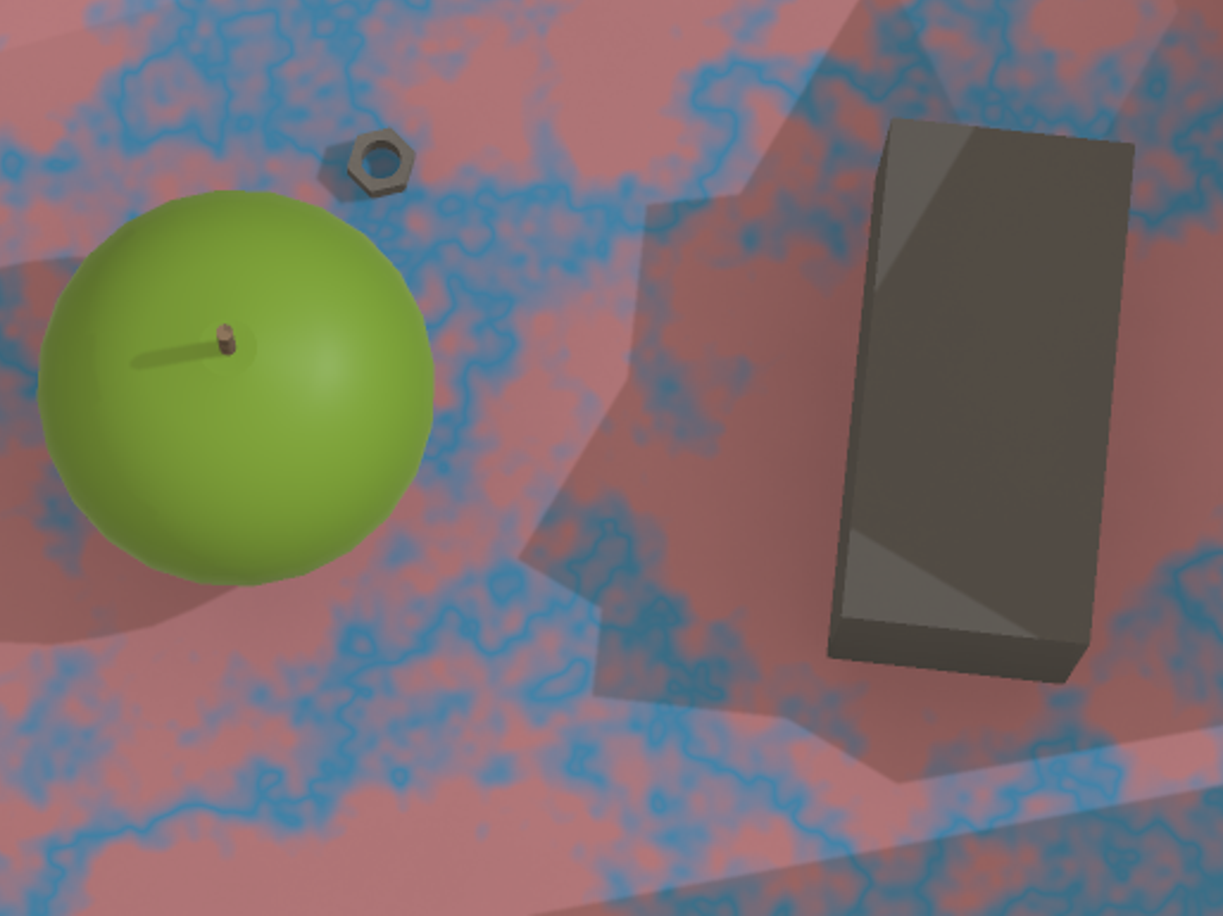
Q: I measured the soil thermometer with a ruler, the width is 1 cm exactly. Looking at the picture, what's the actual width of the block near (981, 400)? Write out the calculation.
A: Distance ≈ 81.8 cm
Endpoints: (856, 388), (1109, 414)
Size in pixels = √((1109 - 856)² + (414 - 388)²) = 254 px
Focal length ≈ 5390 px
Physical size = distance · size in pixels / focal length = 81.8 · 254 / 5390 = 3.9 cm
